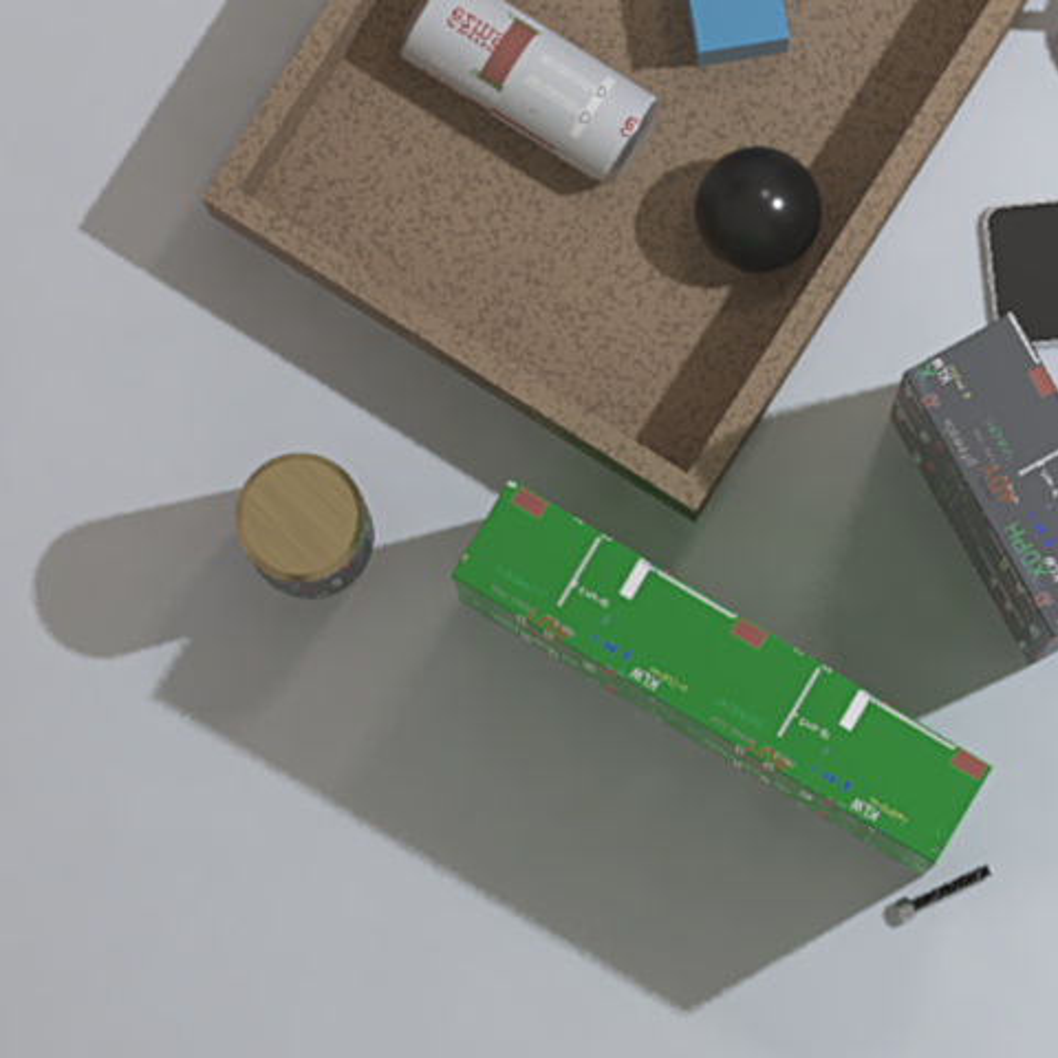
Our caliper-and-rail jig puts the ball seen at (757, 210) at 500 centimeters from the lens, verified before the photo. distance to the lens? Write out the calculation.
Distance from the camera ≈ 500.0 cm (from the question)
There's nothing to calculate: the depth is 500.0 cm.
